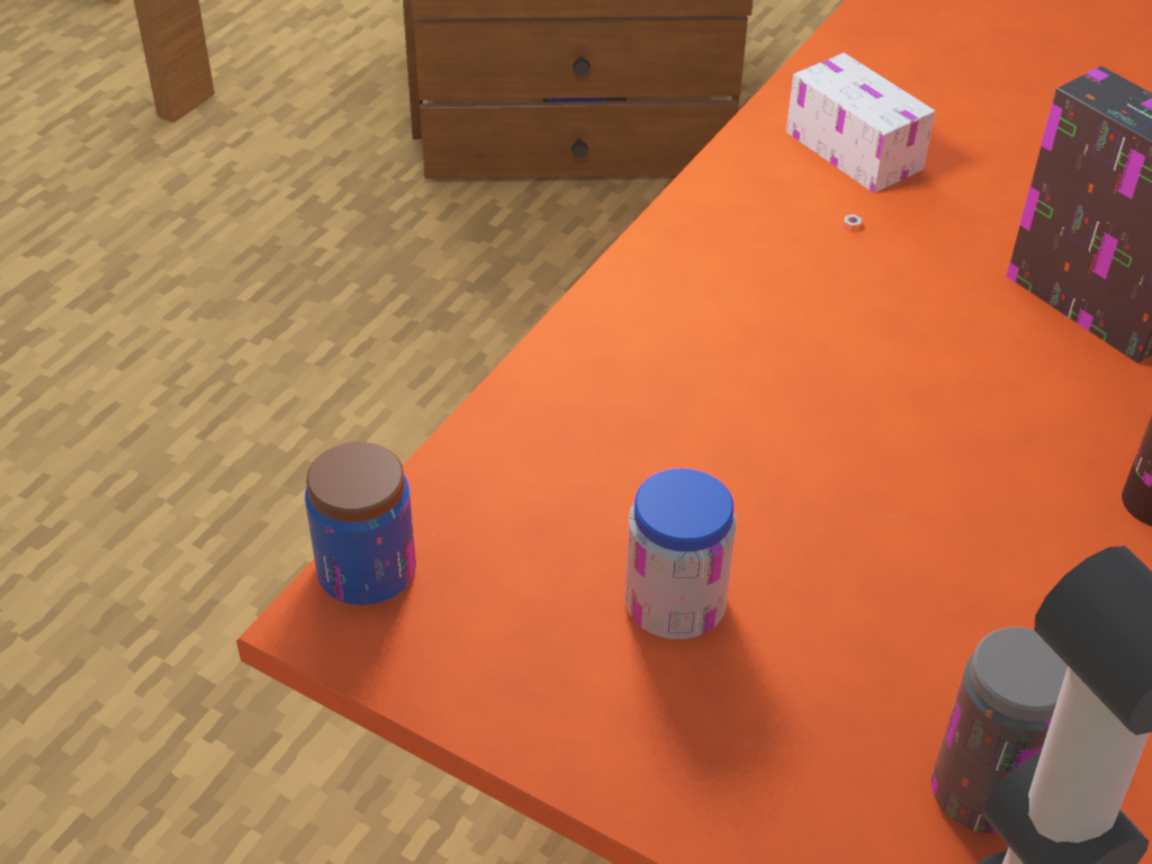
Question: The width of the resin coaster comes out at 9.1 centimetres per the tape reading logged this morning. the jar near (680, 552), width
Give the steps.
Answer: Depth ≈ 116.1 cm
Opposite edges: (628, 549), (731, 557)
Size in the image = √((731 - 628)² + (557 - 549)²) = 103 px
Focal length ≈ 1570 px
Real size = depth × size in the image / focal length = 116.1 × 103 / 1570 = 7.6 cm
